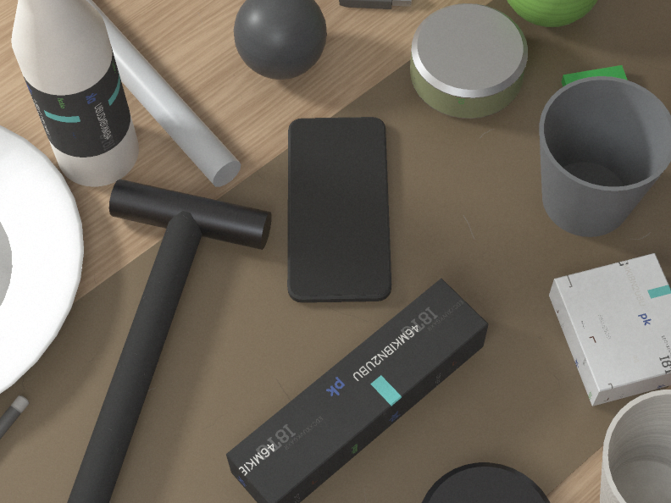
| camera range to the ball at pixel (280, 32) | 89 centimetres. |
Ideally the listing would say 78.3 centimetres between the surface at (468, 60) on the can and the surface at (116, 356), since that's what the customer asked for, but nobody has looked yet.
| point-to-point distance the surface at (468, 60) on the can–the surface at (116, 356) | 32.6 centimetres. |
